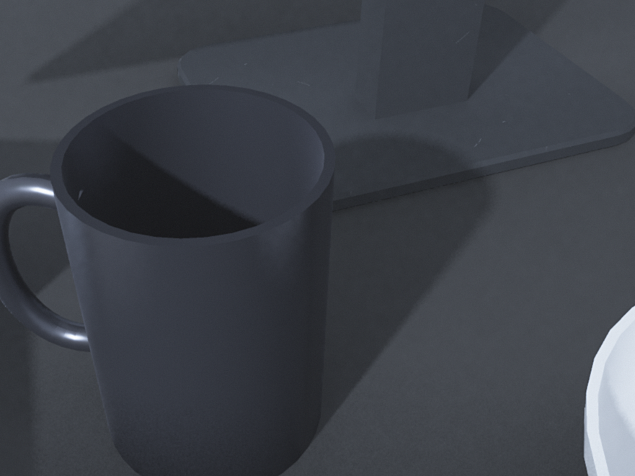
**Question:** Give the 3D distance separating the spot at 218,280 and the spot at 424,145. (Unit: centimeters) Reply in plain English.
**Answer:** As the crow flies, the spot at 218,280 to the spot at 424,145 is 22.6 centimeters.

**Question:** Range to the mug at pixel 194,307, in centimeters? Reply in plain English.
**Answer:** The mug at pixel 194,307 is at a depth of 19.9 centimeters.

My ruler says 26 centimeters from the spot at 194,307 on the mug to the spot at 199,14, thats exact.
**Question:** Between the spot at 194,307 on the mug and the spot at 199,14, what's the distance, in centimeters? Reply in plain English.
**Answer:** As the crow flies, the spot at 194,307 on the mug to the spot at 199,14 is 26 centimeters.

